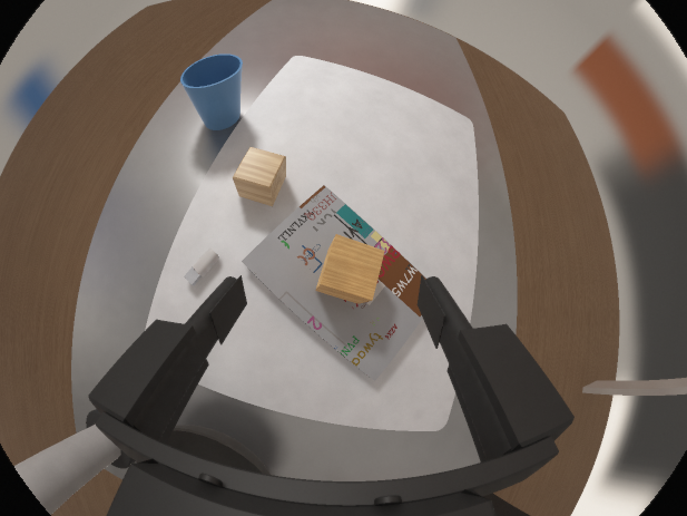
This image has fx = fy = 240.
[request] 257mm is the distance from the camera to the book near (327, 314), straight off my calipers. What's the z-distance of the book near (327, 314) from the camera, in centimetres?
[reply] It's 25.7 cm away.
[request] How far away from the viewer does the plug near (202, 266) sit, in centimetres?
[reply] The camera is 24.1 cm from the plug near (202, 266).
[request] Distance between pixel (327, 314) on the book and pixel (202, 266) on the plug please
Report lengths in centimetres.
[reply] Straight line: 15 cm.
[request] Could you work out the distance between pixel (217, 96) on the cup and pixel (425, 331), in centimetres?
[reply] I get 40.2 cm.
